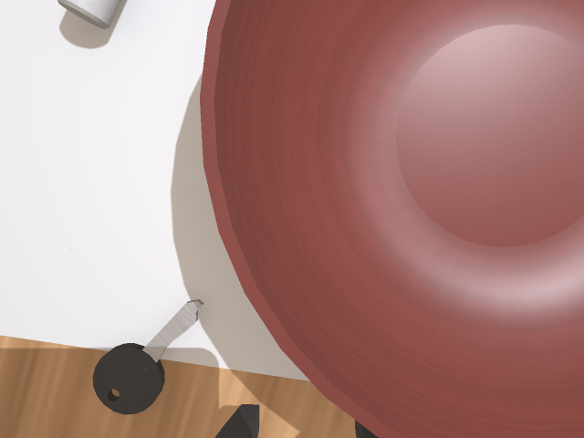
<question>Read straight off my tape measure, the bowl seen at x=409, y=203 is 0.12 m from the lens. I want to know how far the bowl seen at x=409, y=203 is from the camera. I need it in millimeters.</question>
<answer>120</answer>
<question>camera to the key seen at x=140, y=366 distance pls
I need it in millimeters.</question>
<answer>125</answer>
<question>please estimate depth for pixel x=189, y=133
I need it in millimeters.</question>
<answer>124</answer>
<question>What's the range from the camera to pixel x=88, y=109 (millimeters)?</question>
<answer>125</answer>
